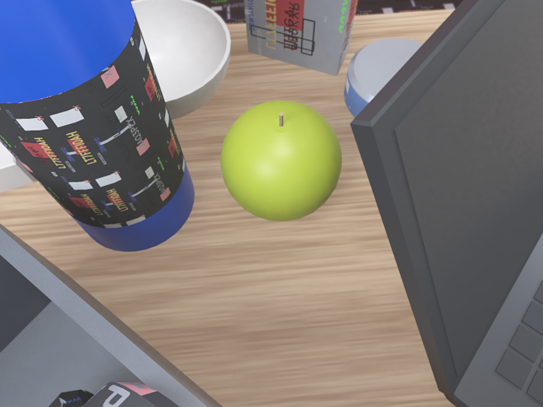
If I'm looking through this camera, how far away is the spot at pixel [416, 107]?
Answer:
0.135 m
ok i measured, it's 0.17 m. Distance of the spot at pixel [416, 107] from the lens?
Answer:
0.17 m
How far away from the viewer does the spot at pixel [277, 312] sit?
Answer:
0.352 m
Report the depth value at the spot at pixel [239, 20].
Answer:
2.297 m
